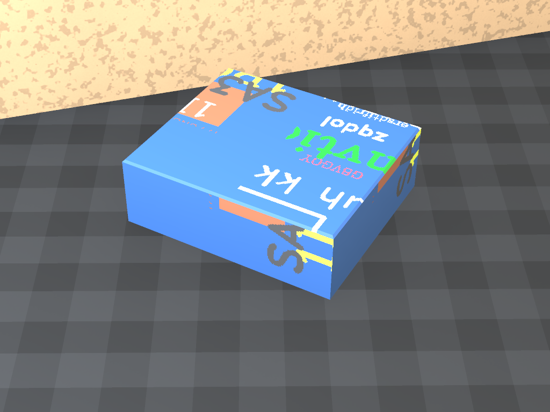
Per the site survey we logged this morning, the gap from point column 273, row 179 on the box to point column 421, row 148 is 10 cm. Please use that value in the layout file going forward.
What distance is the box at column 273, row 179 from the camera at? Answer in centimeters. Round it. 40 cm.
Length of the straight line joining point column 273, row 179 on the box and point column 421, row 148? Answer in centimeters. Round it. 10 cm, as you mentioned.
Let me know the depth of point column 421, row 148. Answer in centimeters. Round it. The depth is 47 cm.
